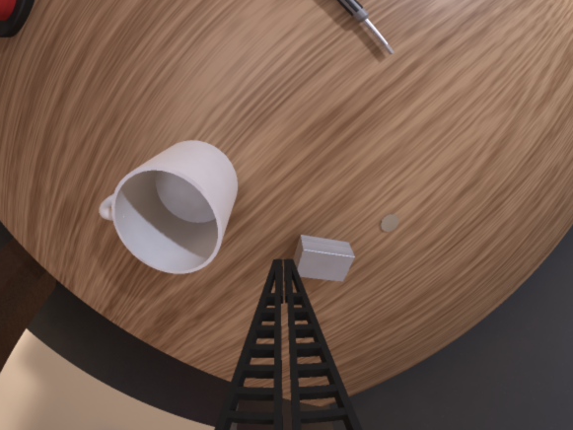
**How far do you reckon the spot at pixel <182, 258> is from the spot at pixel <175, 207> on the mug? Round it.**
Somewhere around 7 cm.

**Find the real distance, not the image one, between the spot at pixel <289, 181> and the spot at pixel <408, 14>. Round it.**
It's about 22 cm.

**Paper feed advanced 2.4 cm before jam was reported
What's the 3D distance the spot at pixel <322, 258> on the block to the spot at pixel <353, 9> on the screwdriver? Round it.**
Roughly 25 cm.

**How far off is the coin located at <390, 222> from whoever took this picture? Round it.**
I'd estimate 27 cm.

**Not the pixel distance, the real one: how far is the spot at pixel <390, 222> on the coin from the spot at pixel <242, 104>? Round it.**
They're about 20 cm apart.

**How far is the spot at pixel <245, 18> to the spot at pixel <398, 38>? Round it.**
My estimate is 14 cm.

